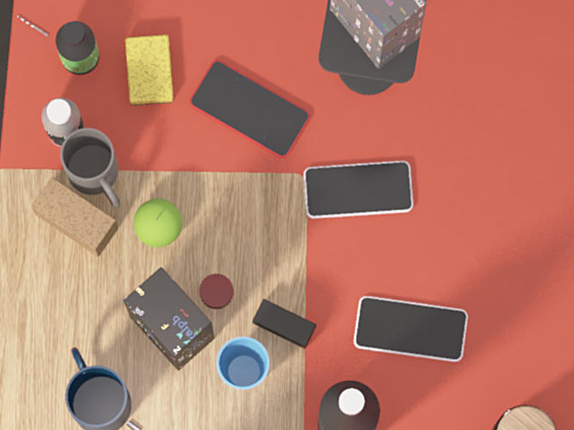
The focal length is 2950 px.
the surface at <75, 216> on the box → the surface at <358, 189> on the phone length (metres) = 0.38
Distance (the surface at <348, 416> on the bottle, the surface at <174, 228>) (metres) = 0.41
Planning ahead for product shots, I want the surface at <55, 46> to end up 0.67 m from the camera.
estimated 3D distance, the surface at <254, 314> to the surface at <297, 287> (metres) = 0.07
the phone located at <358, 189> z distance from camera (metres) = 3.89
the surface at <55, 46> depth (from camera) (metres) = 3.93
